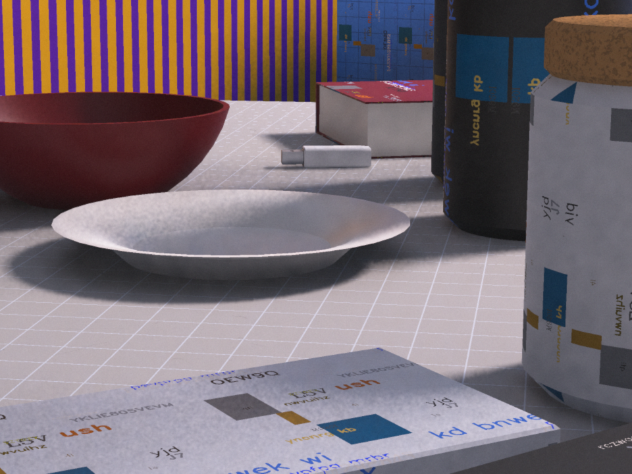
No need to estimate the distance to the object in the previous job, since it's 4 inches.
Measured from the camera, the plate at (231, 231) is 25 inches away.
